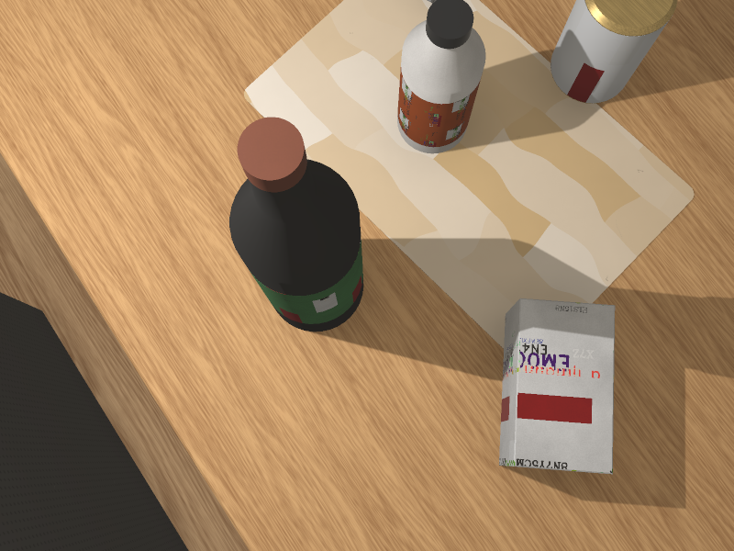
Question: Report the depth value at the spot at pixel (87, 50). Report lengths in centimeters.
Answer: 71.1

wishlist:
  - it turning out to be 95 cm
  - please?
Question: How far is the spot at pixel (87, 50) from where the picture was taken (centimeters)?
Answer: 71.1

